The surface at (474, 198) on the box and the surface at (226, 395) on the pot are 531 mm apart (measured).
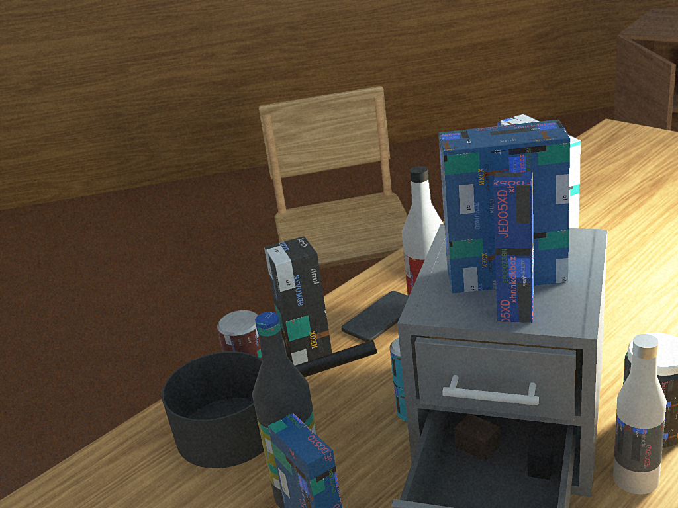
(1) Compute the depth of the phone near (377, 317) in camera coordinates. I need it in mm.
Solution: 1430
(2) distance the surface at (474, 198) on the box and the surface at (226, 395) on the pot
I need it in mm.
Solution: 531
